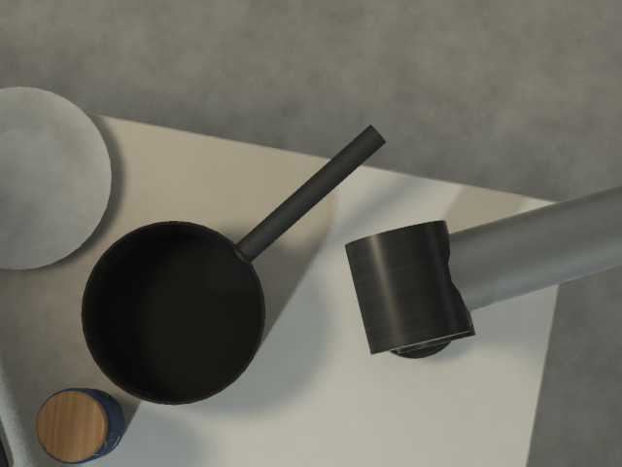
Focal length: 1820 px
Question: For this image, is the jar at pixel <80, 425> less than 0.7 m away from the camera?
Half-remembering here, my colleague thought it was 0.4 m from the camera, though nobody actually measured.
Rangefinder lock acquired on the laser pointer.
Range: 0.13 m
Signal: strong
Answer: no

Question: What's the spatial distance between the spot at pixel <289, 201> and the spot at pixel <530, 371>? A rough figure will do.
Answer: 0.3 m

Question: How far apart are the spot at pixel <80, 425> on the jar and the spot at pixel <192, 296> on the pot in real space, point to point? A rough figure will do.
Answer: 0.2 m

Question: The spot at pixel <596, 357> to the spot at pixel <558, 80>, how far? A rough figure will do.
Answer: 0.4 m

